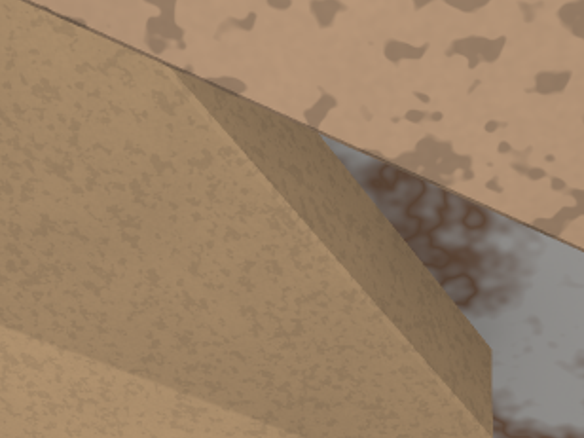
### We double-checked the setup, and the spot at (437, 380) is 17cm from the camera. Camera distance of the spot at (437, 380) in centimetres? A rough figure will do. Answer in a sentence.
The depth is 17cm.

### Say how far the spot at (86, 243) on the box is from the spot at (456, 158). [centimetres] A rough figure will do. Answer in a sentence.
I get 11cm.

